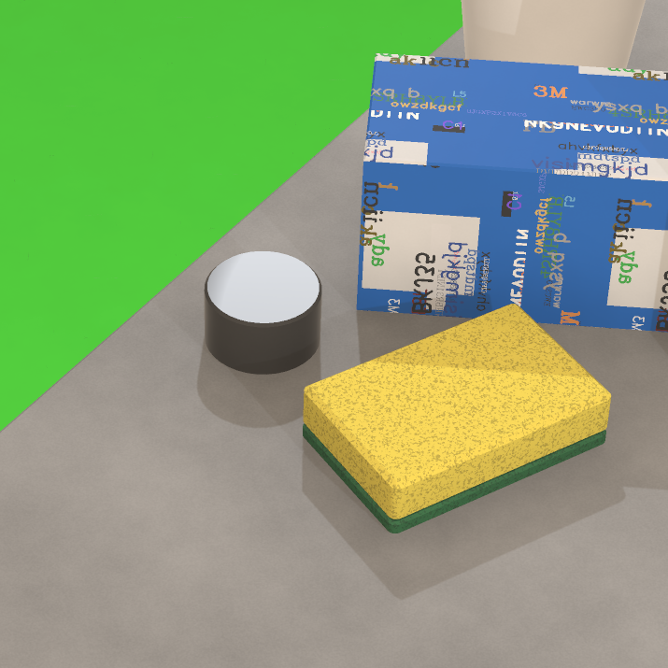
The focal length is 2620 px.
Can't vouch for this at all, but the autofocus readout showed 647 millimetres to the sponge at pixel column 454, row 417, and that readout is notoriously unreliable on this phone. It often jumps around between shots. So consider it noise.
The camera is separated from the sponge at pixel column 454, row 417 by 906 millimetres.
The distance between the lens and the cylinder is 947 millimetres.
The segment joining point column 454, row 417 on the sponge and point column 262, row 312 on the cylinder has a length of 86 millimetres.
